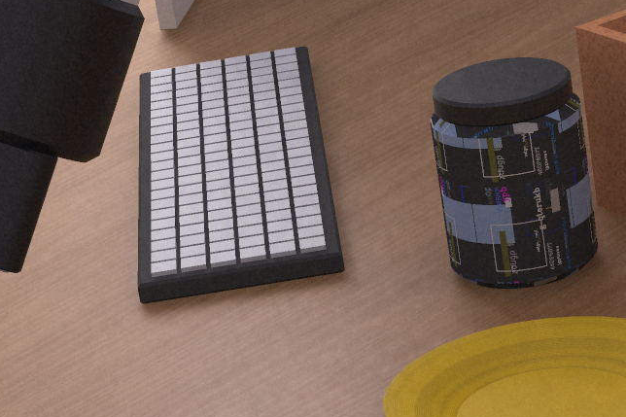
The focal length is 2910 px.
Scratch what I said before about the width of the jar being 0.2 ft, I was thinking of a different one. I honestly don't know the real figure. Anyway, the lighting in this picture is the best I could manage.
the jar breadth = 0.3 ft
